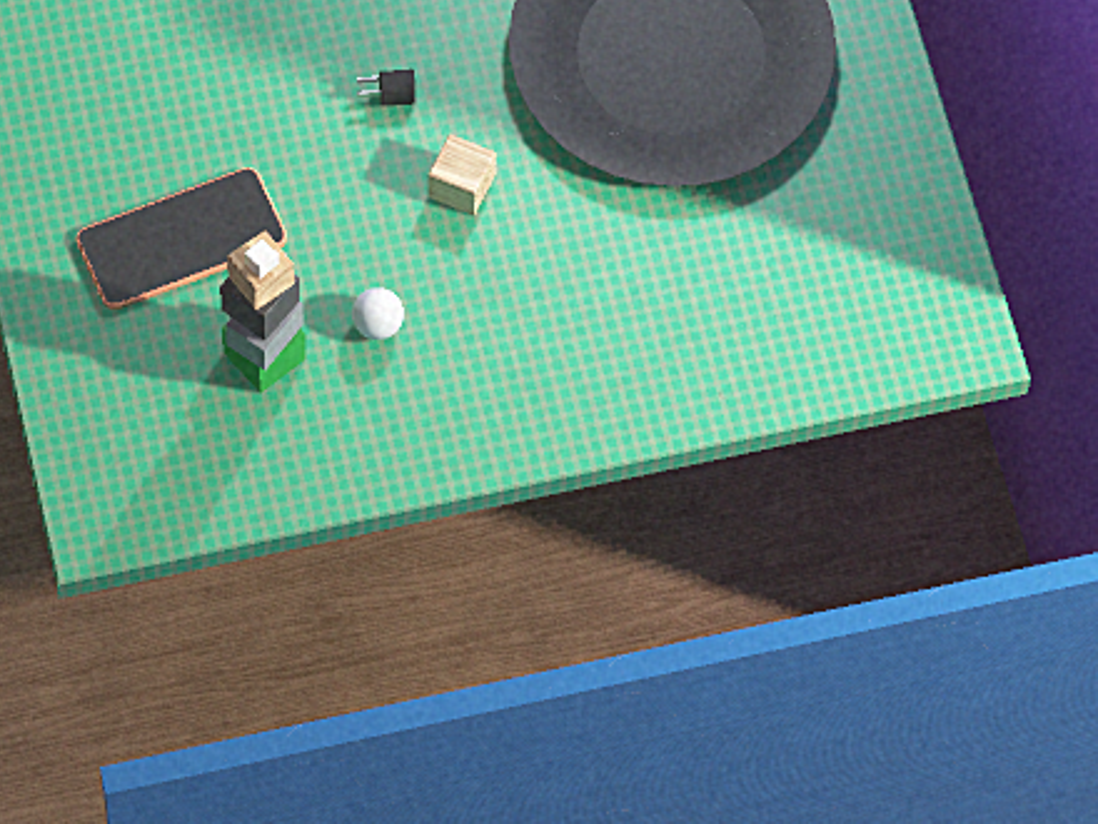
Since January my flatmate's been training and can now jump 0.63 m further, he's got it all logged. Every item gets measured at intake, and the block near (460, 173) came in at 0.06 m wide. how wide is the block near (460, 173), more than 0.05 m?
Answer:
yes
